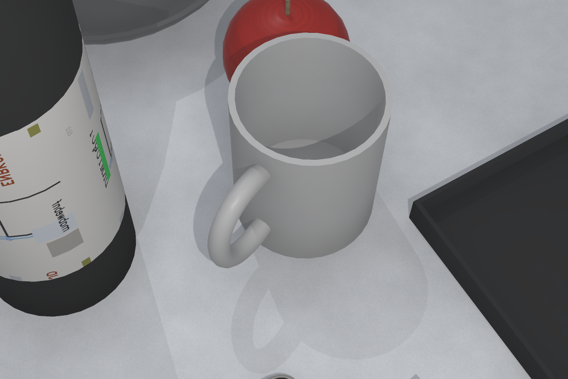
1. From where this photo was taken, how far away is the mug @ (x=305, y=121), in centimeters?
About 46.6 centimeters.
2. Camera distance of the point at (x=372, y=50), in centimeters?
The depth is 51.7 centimeters.
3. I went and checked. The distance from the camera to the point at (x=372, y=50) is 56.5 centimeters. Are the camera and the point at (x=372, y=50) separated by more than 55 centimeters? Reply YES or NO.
YES
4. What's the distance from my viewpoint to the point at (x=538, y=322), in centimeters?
It's 46.9 centimeters away.
